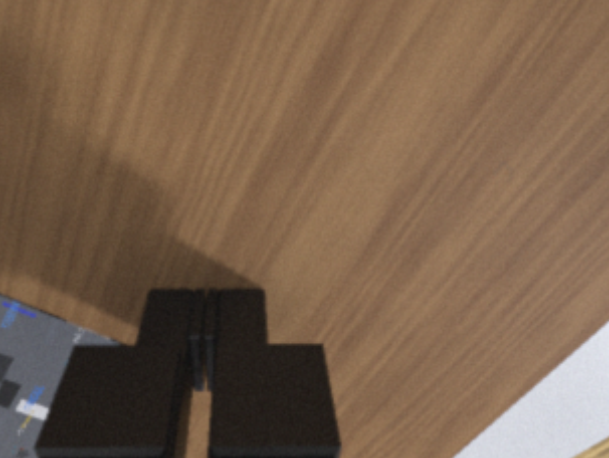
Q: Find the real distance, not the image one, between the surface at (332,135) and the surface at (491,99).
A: 3.1 centimeters
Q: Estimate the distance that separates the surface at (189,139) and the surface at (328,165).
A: 2.9 centimeters
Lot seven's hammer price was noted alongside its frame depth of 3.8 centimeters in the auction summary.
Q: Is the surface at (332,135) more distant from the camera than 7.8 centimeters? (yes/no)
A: yes
